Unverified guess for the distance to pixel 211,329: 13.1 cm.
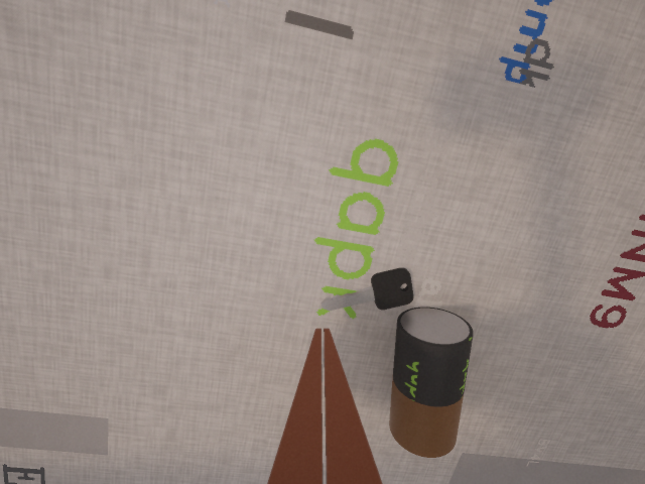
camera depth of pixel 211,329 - 16.6 cm
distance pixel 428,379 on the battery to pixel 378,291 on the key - 4.3 cm
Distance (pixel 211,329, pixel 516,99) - 17.1 cm
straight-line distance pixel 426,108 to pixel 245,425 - 18.2 cm
